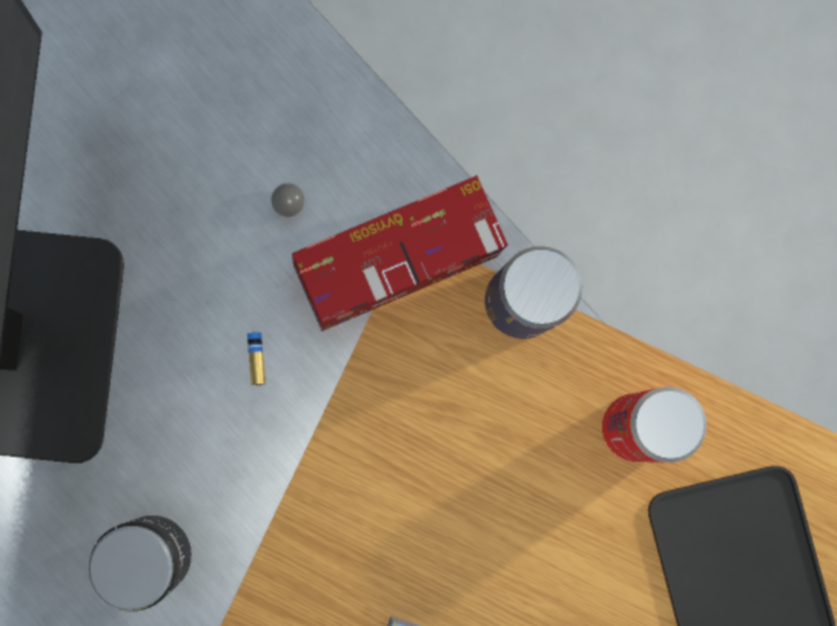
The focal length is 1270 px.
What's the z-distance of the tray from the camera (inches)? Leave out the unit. 47.7
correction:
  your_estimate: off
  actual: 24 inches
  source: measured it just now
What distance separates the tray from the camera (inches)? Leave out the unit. 24
